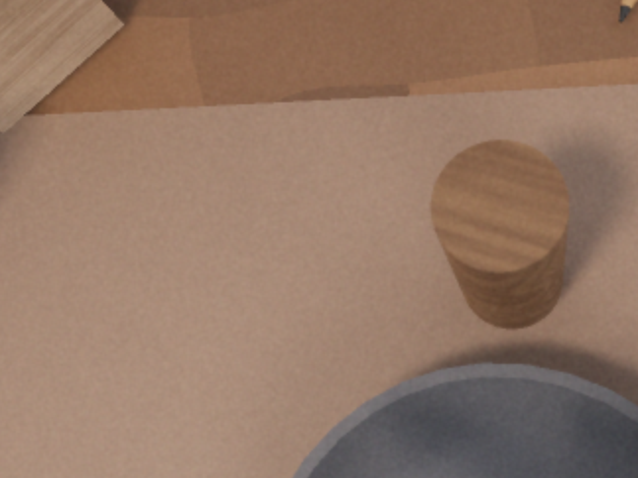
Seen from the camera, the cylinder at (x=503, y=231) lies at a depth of 16.9 cm.
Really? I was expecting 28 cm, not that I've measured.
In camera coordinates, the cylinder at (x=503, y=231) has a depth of 16.9 cm.
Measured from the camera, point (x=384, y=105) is 25.4 cm away.
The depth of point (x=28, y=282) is 26.6 cm.
